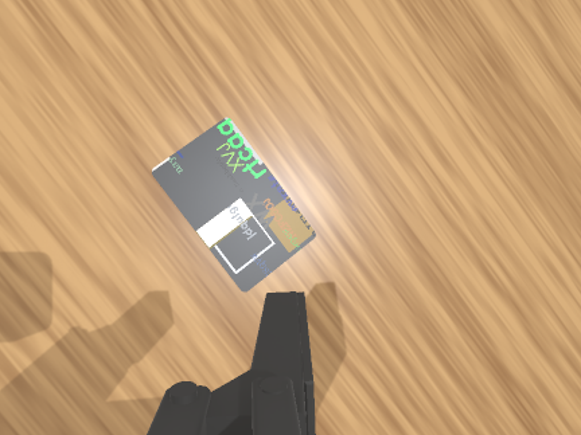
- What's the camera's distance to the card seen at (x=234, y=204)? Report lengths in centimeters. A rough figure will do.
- 30 centimetres
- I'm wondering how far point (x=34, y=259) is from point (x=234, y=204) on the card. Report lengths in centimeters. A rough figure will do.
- 11 centimetres
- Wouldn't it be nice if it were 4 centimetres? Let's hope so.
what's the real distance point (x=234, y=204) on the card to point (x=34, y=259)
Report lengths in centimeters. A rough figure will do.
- 11 centimetres
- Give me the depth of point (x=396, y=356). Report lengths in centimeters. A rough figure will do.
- 32 centimetres
